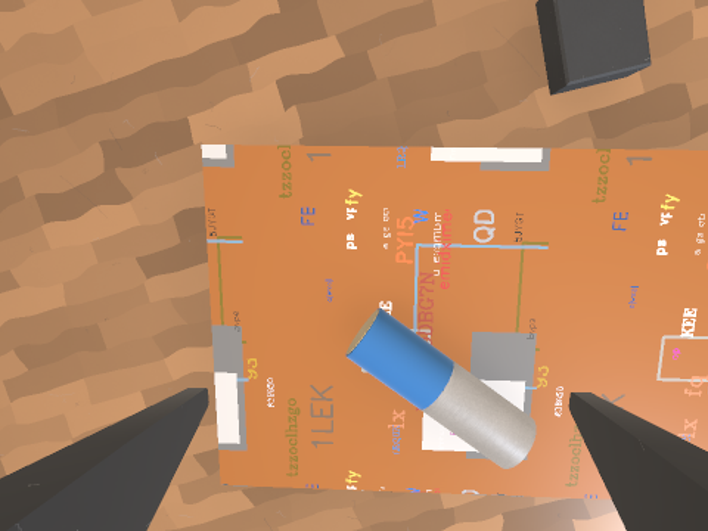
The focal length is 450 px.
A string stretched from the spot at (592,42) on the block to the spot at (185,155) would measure 16 centimeters.
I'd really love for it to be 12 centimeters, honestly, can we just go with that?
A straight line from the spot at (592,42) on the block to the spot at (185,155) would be 16 centimeters long.
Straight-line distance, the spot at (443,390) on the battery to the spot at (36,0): 21.6 centimeters.
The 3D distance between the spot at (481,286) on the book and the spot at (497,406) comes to 4.2 centimeters.
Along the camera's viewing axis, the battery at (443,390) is 15 centimeters out.
